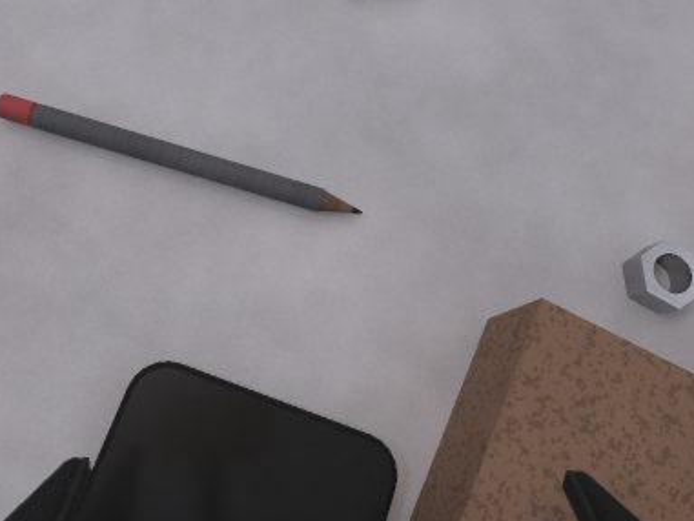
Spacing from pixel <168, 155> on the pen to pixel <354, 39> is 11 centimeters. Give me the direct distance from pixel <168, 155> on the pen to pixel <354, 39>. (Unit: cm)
Taking depth into account, pixel <168, 155> on the pen and pixel <354, 39> are 11 centimeters apart.
